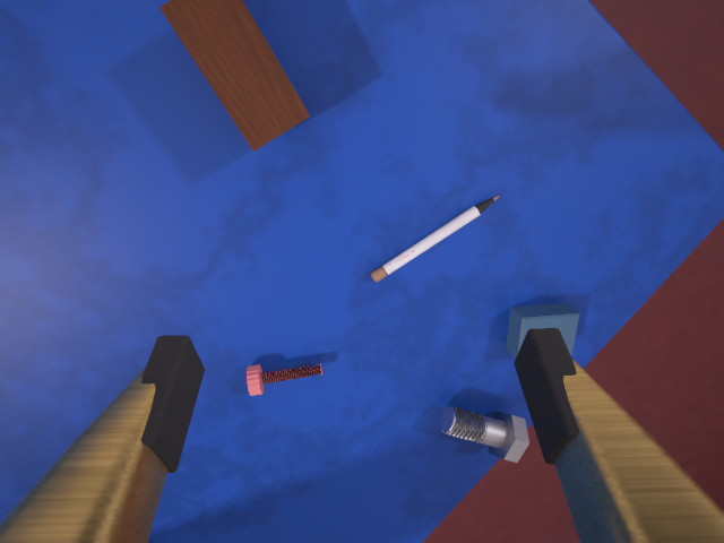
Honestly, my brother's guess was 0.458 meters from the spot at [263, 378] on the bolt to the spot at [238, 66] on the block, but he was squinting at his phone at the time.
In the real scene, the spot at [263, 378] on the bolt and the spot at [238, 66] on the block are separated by 0.184 meters, point to point.
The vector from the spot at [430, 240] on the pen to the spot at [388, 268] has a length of 0.031 meters.
